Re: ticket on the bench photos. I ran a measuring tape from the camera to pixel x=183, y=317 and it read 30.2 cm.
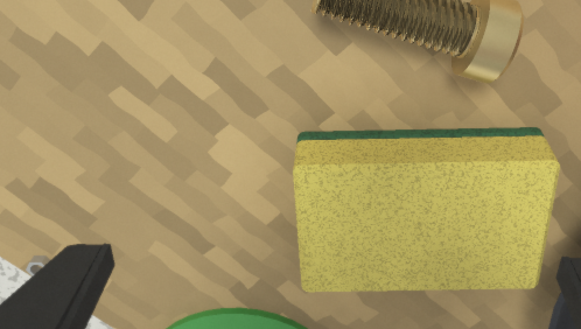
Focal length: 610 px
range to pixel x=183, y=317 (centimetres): 30.2
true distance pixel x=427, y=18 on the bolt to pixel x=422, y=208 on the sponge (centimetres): 7.2
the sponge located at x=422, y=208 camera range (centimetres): 22.4
